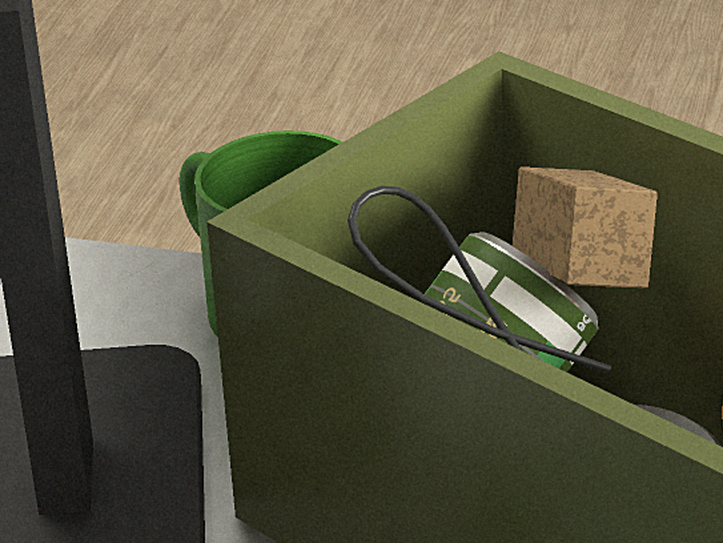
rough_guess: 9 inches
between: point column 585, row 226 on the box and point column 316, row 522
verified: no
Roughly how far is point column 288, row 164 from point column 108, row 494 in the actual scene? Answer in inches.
9.1 inches
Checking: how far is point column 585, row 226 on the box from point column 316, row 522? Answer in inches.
7.4 inches
